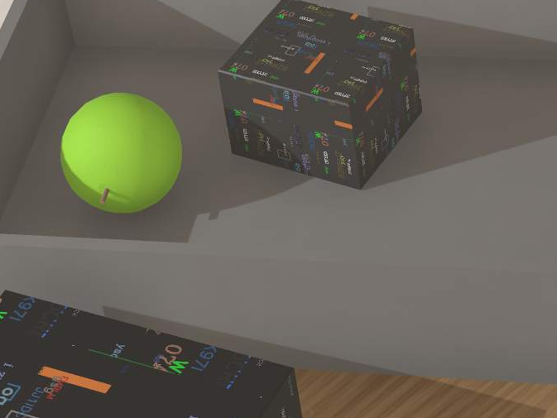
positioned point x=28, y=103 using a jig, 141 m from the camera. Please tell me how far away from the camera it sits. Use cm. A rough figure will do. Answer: About 141 centimetres, going by the photo. Is 141 m a typo?
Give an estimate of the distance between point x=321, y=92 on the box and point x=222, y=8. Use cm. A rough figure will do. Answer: ~14 centimetres
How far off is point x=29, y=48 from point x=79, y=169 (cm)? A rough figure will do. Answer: ~11 centimetres
